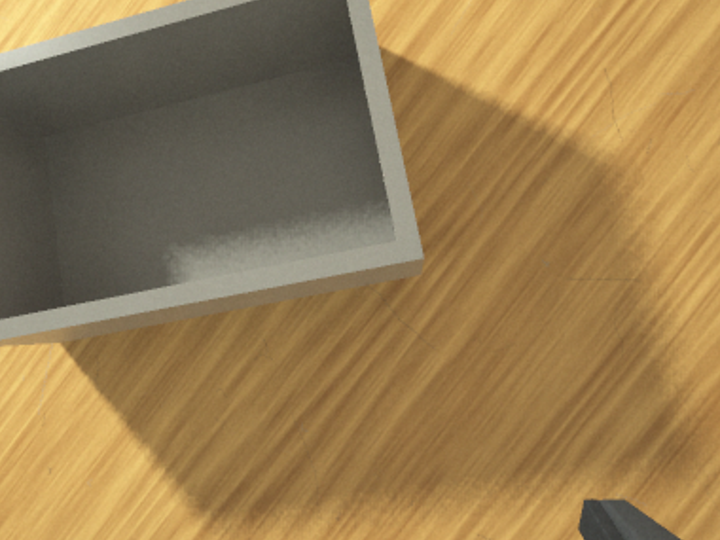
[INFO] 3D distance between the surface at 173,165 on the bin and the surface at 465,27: 11cm.
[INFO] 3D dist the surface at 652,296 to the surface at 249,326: 12cm.
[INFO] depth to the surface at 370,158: 21cm.
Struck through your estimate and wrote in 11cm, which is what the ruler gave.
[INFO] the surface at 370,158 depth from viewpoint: 11cm.
